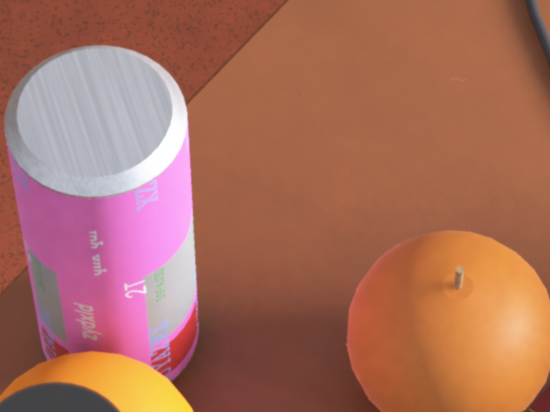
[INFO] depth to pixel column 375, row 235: 80.2 cm
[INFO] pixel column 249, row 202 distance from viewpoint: 80.9 cm
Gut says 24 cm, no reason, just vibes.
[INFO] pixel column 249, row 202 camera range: 80.9 cm
